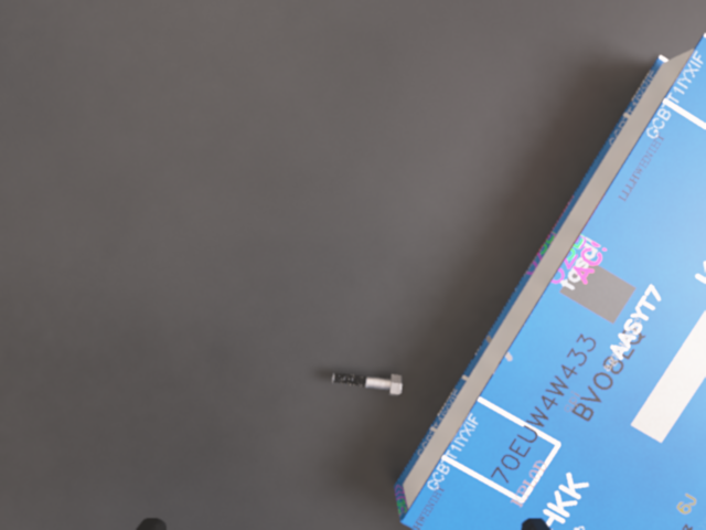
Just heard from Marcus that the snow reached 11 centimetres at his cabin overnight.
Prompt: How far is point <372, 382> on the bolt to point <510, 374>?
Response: The straight-line distance between point <372, 382> on the bolt and point <510, 374> is 4.4 centimetres.

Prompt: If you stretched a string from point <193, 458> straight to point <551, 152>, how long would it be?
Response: Point <193, 458> and point <551, 152> are 15.7 centimetres apart.

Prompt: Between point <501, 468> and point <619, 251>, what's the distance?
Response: A string stretched from point <501, 468> to point <619, 251> would measure 7.3 centimetres.

